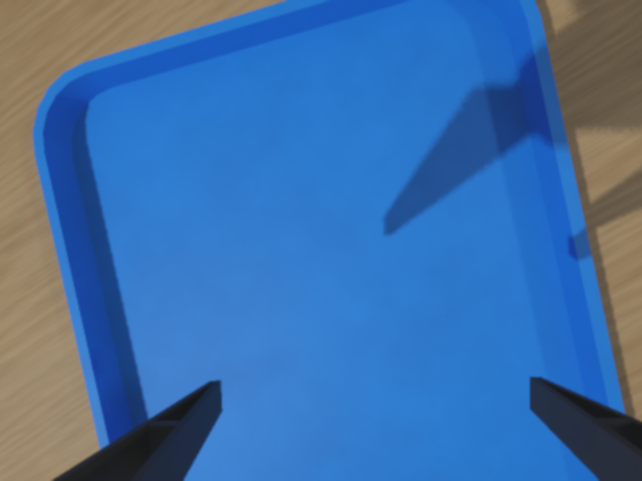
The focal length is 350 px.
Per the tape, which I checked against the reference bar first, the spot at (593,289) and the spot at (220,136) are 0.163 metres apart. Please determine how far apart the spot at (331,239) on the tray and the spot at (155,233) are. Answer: Straight line: 0.083 metres.
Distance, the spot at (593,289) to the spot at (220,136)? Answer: From what you told me, 0.163 metres.
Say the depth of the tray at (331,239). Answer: That's 0.154 metres.
